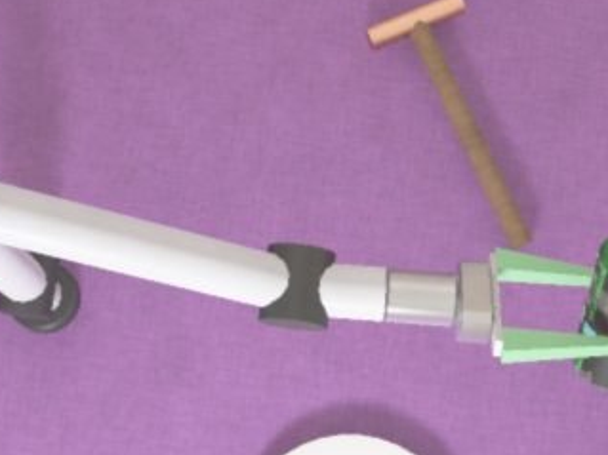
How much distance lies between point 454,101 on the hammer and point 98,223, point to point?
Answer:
Approximately 0.567 m
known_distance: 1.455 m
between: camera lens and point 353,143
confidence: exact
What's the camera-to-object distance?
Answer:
1.455 m
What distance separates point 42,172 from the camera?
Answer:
Approximately 1.451 m
